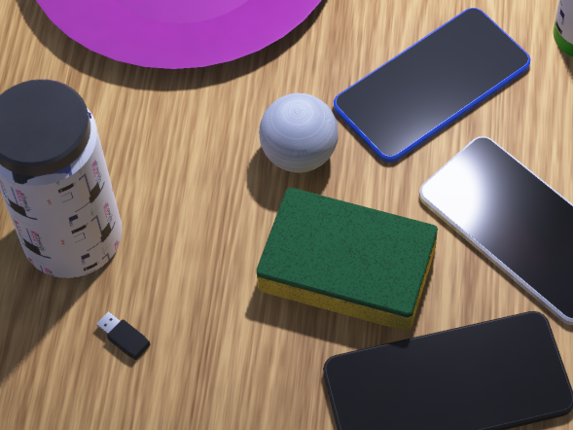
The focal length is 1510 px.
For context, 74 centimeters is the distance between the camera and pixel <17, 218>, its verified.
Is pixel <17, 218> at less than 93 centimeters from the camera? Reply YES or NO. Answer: YES
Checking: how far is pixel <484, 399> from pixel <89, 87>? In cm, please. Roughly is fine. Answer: 28 centimeters
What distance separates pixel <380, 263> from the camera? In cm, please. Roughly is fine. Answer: 76 centimeters
